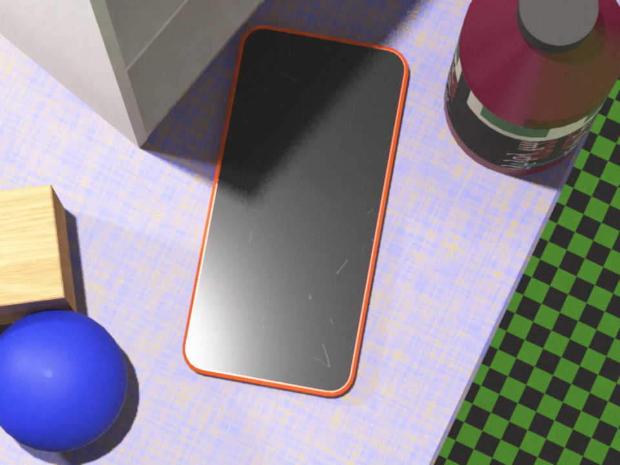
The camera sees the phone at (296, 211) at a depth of 1.095 m.
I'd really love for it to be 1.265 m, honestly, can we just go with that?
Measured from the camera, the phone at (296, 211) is 1.095 m away.
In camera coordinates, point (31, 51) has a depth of 1.089 m.
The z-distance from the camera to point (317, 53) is 1.106 m.
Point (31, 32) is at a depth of 1.031 m.
